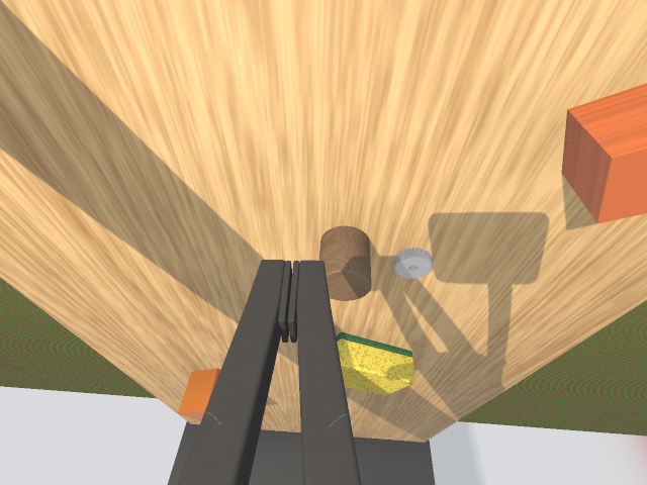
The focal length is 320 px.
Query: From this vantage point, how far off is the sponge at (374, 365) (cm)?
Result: Around 32.5 centimeters.
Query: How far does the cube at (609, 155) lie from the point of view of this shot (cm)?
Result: Around 12.1 centimeters.
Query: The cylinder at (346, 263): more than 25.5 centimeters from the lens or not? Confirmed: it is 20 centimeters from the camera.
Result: No.
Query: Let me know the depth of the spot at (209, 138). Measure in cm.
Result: Around 17.7 centimeters.
